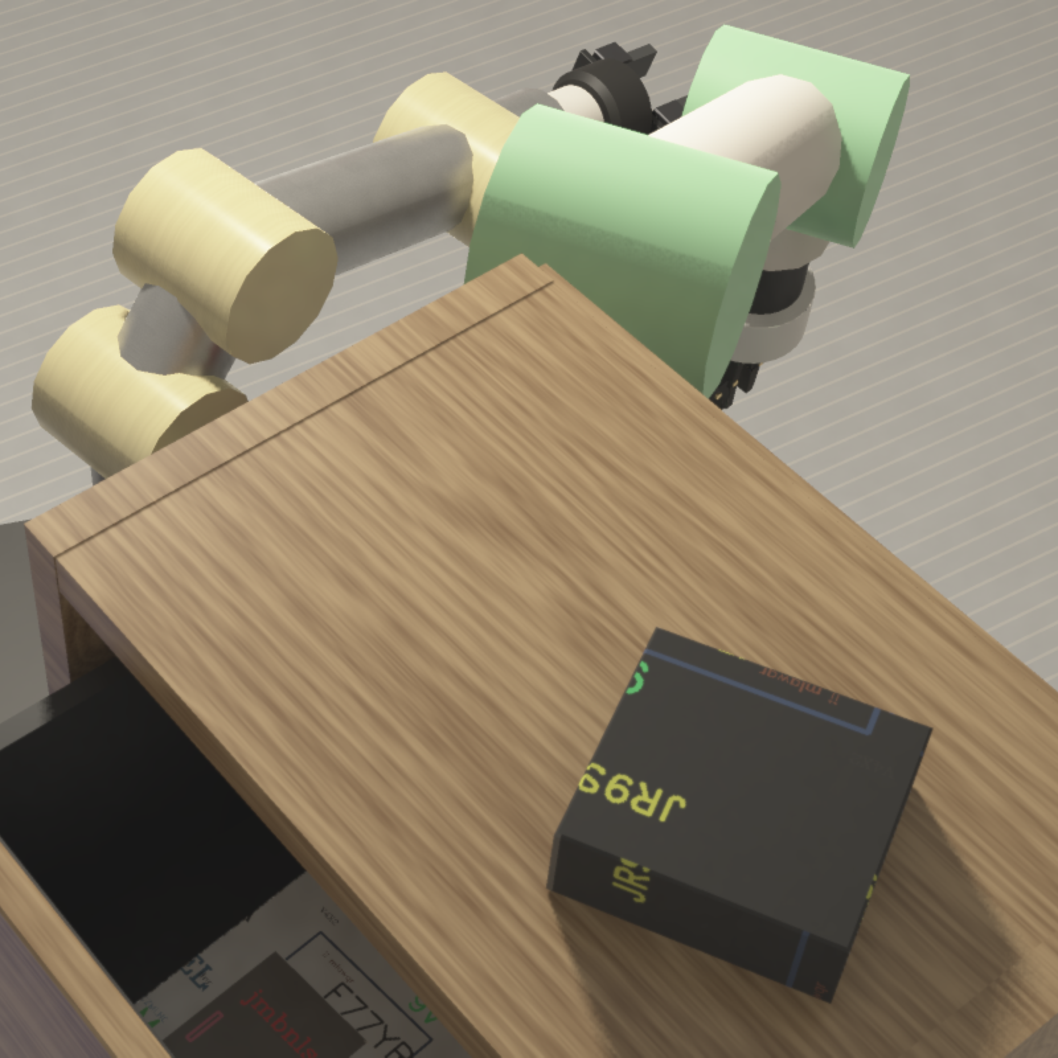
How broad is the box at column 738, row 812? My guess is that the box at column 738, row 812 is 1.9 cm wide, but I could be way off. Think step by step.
Distance from the camera ≈ 58.0 cm
Endpoints: (593, 757), (881, 865)
Size in pixels = √((881 − 593)² + (865 − 757)²) = 308 px
Focal length ≈ 2290 px
True size = distance from the camera × size in pixels ÷ focal length = 58.0 × 308 ÷ 2290 = 7.8 cm
